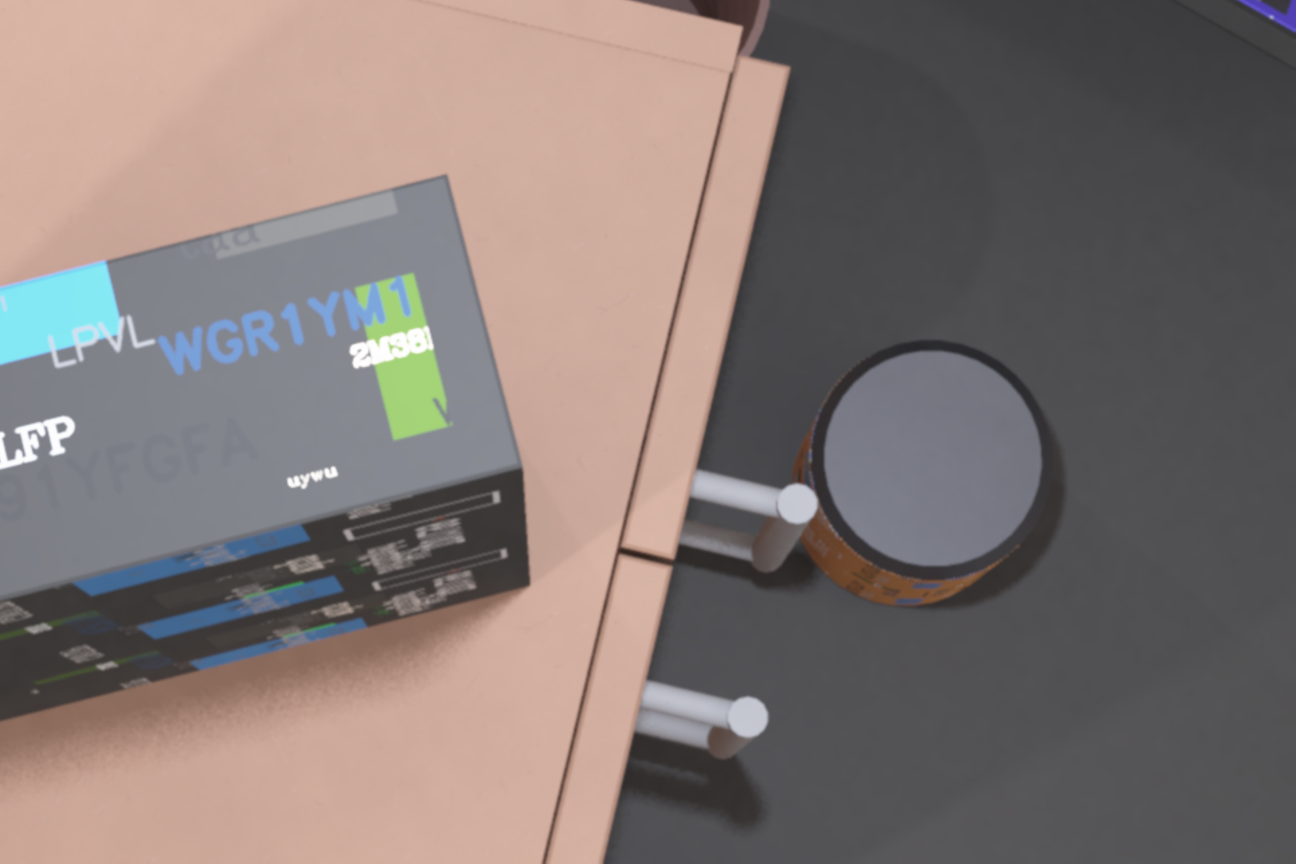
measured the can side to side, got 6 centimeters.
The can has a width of 6 centimeters.
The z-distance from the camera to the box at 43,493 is 61 centimeters.
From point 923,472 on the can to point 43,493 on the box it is 42 centimeters.
